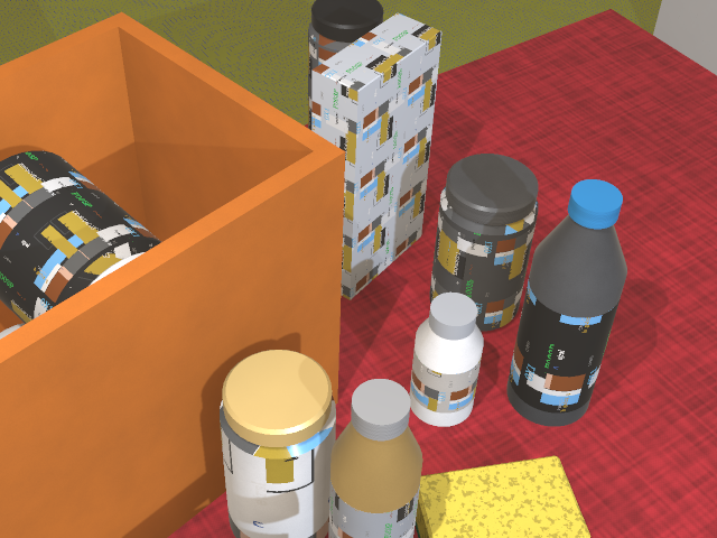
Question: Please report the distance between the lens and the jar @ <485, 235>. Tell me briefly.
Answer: Somewhere near 716 mm.

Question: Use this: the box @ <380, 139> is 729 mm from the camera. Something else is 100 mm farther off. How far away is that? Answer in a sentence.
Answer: Going by the figure you gave, it's 829 mm.

